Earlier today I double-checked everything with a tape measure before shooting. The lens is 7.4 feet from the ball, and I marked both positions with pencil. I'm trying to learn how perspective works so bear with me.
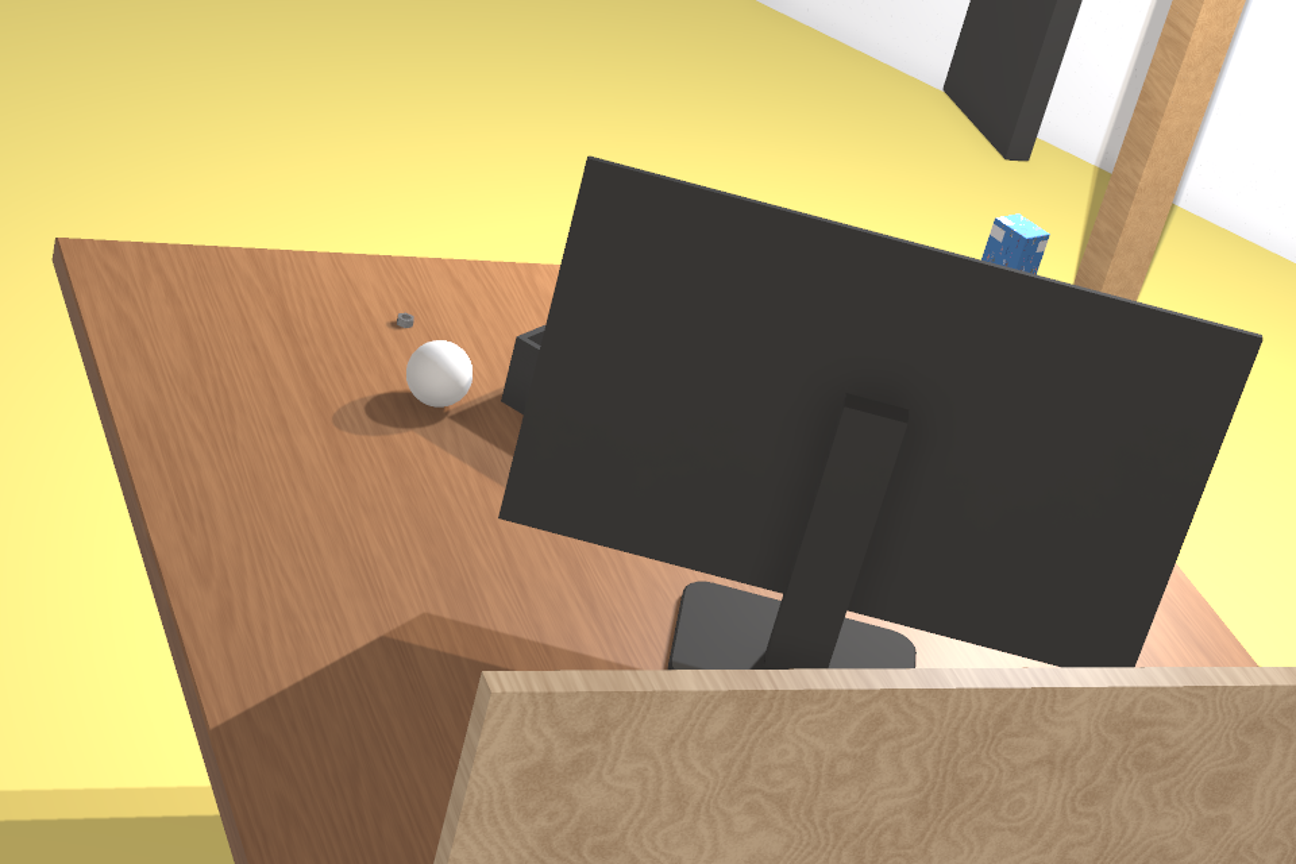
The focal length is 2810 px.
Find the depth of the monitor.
~6.4 feet
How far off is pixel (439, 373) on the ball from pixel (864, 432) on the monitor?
~1.4 feet
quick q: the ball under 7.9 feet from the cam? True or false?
true
